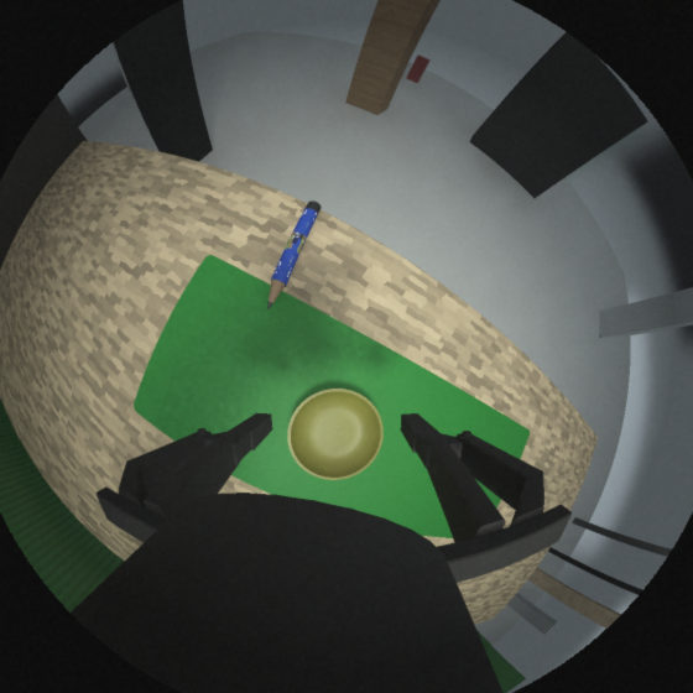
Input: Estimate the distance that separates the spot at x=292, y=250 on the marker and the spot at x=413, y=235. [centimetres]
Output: 107.1 centimeters
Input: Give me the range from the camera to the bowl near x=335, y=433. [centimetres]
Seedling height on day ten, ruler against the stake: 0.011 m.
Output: 25.1 centimeters
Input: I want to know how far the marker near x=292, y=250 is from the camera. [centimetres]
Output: 24.7 centimeters
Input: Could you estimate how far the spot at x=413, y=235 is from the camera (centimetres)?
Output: 111.7 centimeters
